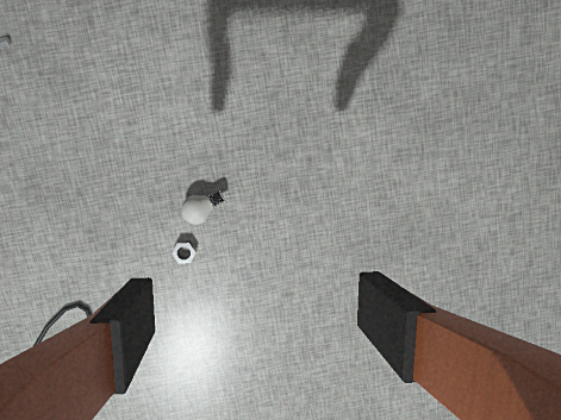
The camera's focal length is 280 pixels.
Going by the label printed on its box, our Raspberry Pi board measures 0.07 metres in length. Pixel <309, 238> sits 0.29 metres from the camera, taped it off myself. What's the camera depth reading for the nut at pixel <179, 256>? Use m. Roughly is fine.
0.26
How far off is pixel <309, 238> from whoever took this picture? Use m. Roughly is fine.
0.29
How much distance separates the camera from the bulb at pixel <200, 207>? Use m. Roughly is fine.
0.24
